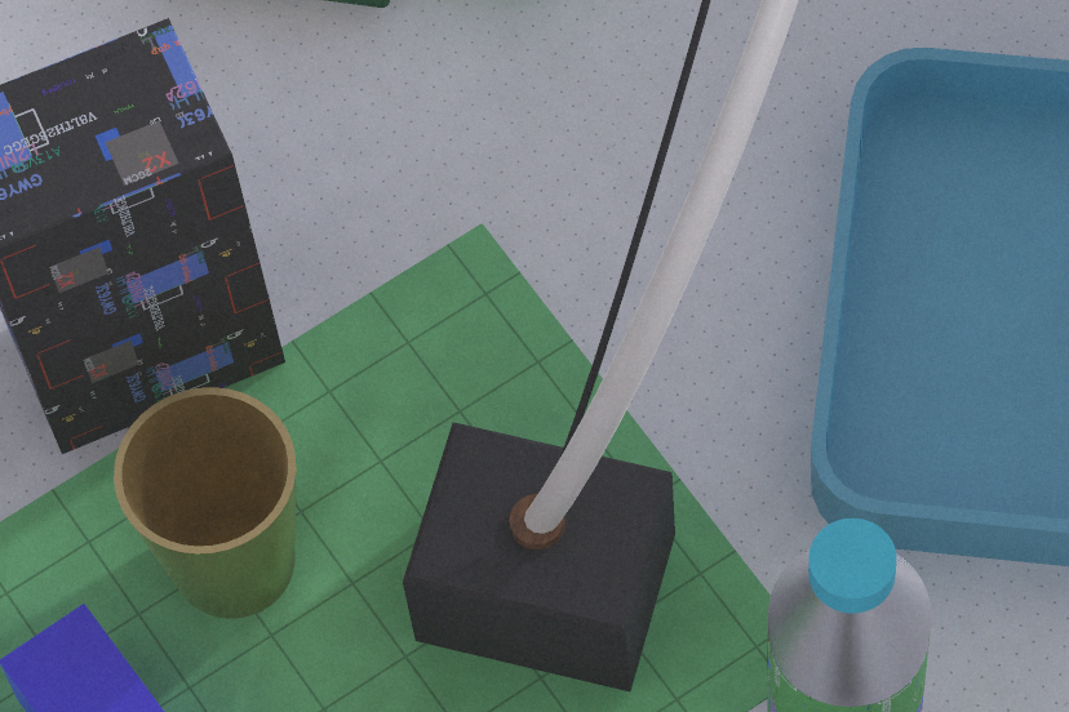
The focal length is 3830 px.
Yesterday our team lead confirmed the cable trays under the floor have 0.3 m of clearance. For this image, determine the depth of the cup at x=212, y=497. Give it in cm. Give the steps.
True size: about 6.5 cm
Opposite edges: (119, 503), (295, 503)
Apparent size = 295 - 119 = 176 px
Distance from the camera = focal length * true size / apparent size = 3830 * 6.5 / 176 = 141.4 cm
